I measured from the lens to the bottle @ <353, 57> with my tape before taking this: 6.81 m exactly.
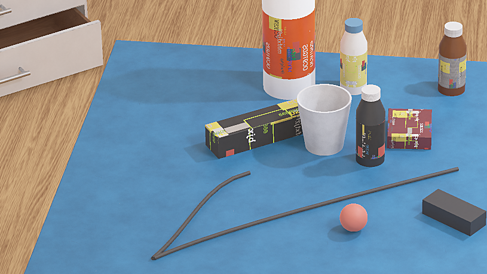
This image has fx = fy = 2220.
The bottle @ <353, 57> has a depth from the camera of 6.81 m.
